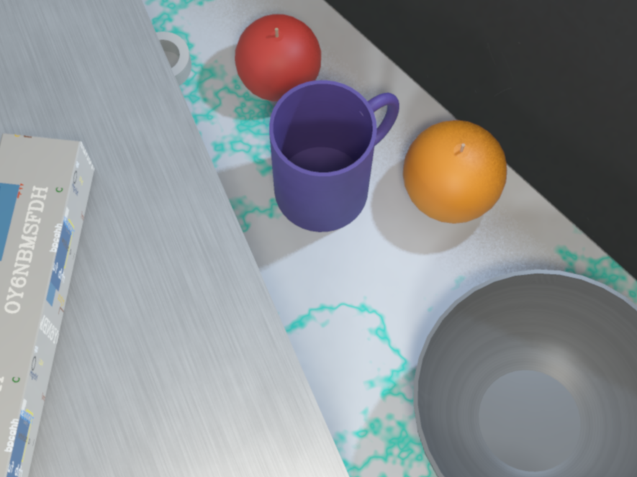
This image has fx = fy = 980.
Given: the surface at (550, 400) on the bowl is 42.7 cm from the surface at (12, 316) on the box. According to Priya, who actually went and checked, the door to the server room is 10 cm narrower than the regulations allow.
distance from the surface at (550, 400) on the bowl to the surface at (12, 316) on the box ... 42.7 cm
